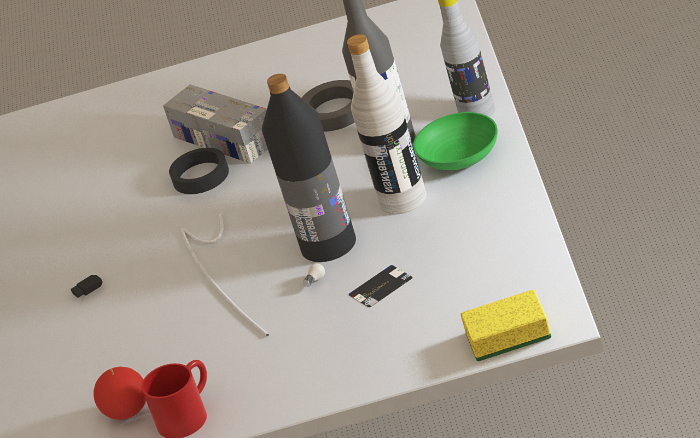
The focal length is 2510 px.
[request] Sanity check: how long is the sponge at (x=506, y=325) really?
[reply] About 0.11 m.
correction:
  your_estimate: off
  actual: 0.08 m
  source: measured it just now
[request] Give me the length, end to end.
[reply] 0.08 m.
